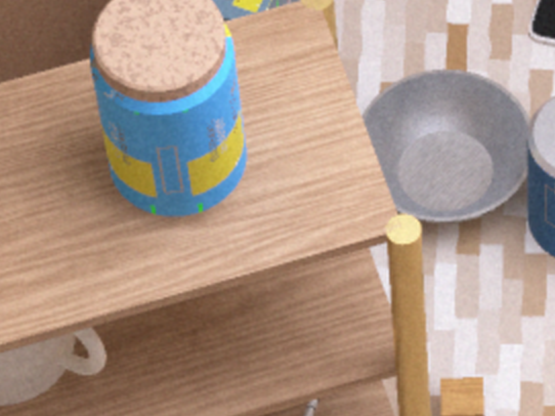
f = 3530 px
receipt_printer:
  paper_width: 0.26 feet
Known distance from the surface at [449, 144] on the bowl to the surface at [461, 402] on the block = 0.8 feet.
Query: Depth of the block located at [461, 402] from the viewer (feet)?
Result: That's 8.7 feet.
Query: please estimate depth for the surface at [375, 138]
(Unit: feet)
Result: 9.1 feet.
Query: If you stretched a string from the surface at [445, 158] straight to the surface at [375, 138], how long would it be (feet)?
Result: 0.2 feet
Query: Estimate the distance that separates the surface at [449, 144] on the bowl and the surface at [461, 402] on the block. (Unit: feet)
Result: It comes to 0.8 feet.
